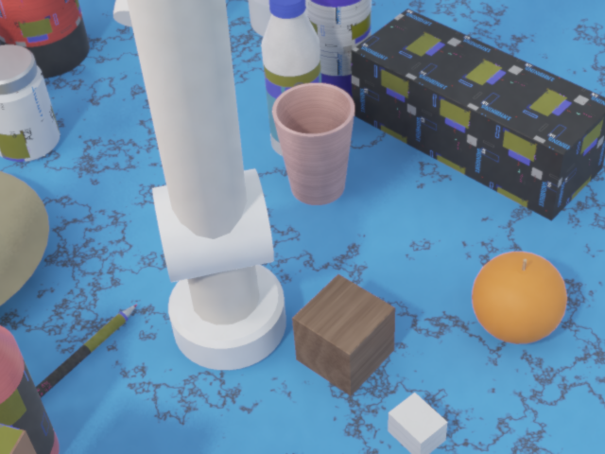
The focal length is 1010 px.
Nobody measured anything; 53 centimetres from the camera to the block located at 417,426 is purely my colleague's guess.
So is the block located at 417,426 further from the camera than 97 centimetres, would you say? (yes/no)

no

